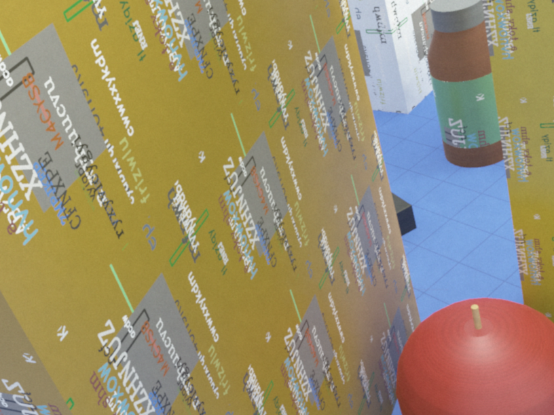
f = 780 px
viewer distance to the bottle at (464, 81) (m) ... 0.47
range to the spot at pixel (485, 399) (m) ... 0.282
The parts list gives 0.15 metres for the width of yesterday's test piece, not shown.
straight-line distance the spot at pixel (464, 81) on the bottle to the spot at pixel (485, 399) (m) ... 0.238
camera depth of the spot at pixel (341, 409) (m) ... 0.305
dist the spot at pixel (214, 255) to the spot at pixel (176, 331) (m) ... 0.027
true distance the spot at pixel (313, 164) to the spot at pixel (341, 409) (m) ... 0.097
